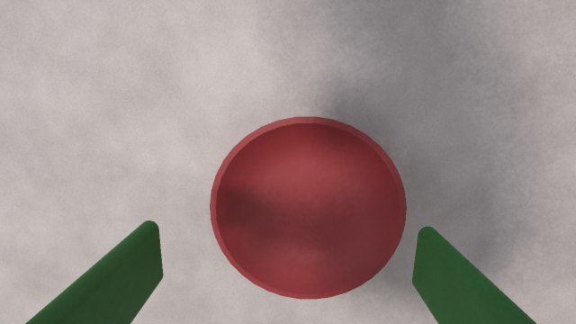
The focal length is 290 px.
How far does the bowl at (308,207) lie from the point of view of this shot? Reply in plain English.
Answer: The camera sees the bowl at (308,207) at a depth of 0.154 metres.
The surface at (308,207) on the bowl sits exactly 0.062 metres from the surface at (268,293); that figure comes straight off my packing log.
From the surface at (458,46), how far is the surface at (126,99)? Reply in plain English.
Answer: Straight-line distance, the surface at (458,46) to the surface at (126,99): 0.166 metres.
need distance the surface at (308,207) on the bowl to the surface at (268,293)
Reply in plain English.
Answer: Measured point to point, the surface at (308,207) on the bowl and the surface at (268,293) are 0.062 metres apart.
